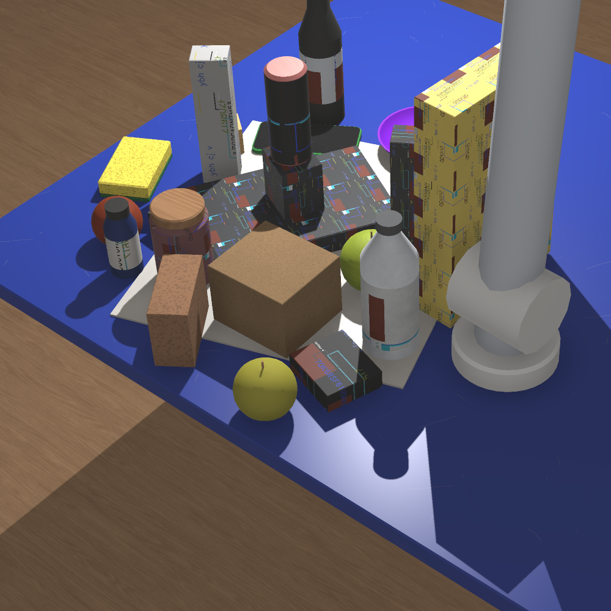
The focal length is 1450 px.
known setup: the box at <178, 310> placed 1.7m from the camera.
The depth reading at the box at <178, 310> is 1.7m.
